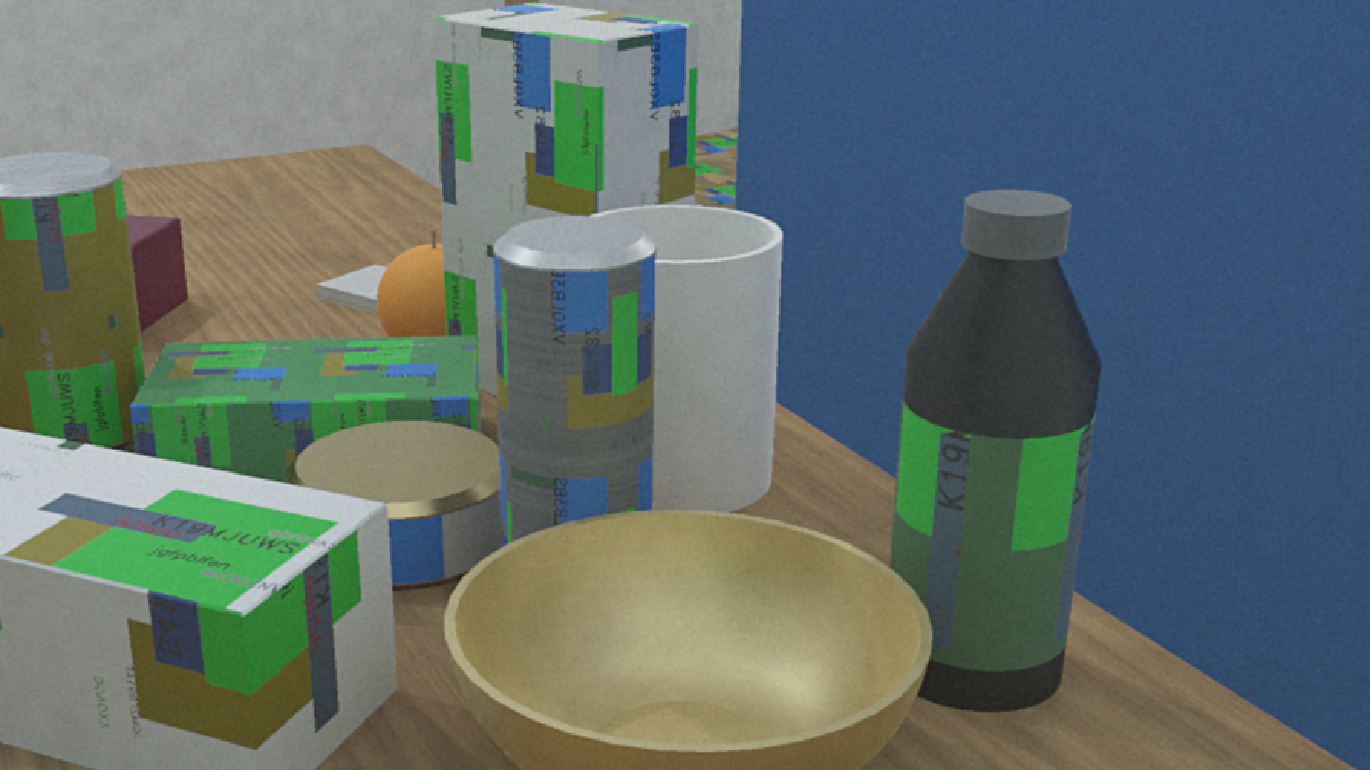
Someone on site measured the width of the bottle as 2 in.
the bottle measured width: 2 in
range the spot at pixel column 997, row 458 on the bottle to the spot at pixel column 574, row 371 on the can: 4.8 in
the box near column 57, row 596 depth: 16.4 in
